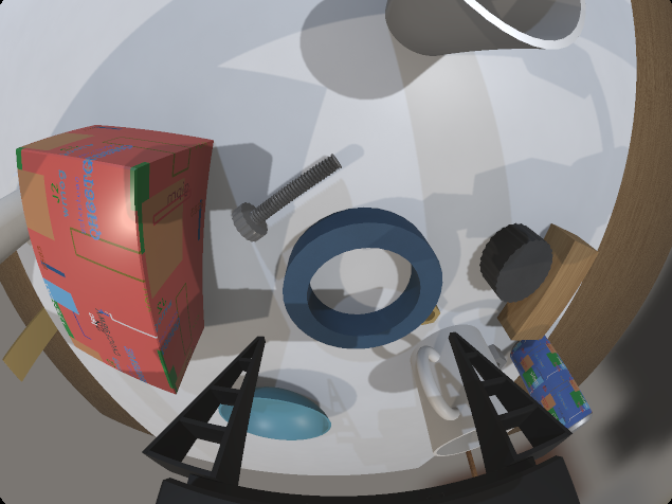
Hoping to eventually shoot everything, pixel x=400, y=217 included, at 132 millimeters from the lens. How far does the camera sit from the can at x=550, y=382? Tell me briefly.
The can at x=550, y=382 sits 180 millimeters from the camera.
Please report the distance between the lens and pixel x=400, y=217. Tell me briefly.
The camera is separated from pixel x=400, y=217 by 161 millimeters.
